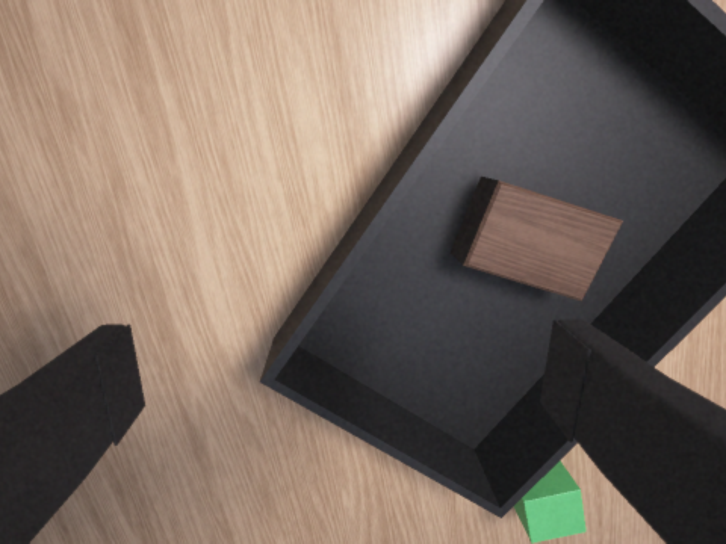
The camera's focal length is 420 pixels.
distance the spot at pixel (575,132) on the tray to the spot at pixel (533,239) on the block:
63mm.
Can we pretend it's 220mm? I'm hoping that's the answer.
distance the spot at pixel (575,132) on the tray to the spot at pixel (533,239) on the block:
63mm.
